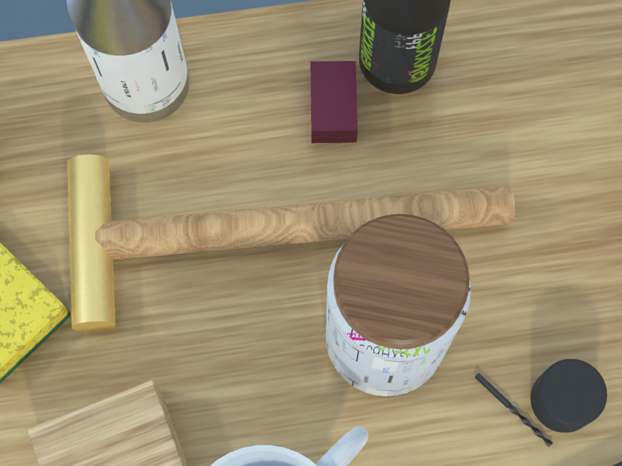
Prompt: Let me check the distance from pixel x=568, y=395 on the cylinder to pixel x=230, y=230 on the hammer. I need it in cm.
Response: 22.9 centimeters

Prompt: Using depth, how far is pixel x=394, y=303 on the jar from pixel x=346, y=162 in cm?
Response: 19.7 centimeters

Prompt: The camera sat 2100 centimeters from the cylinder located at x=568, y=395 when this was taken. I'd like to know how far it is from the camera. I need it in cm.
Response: That 2100 centimeters doesn't fit this picture. I'd estimate 65 centimeters.

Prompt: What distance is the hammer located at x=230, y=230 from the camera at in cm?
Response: 69 centimeters

